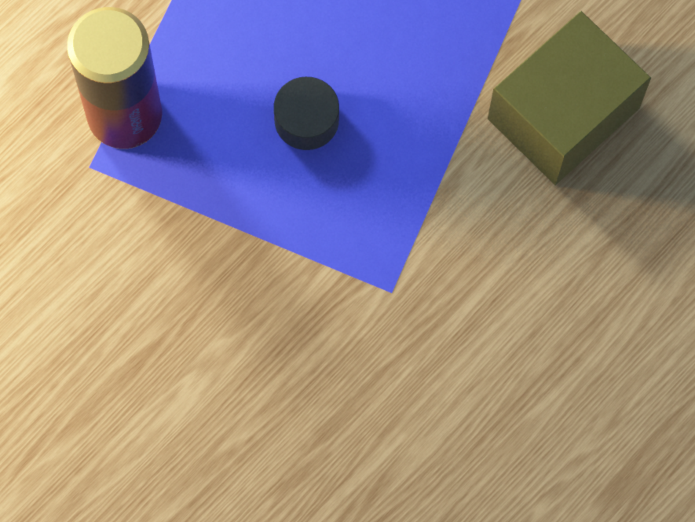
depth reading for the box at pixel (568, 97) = 1.53 m.
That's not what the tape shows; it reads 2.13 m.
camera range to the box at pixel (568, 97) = 2.13 m.
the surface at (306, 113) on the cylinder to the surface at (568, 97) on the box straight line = 0.25 m.
